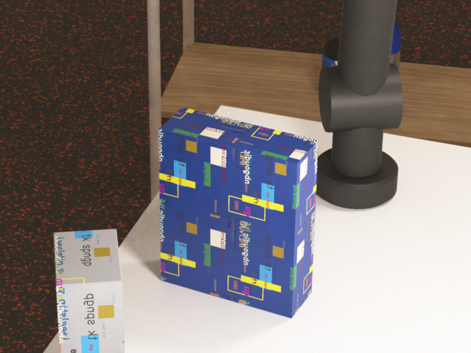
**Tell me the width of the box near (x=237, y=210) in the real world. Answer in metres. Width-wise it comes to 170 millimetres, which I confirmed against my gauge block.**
0.17

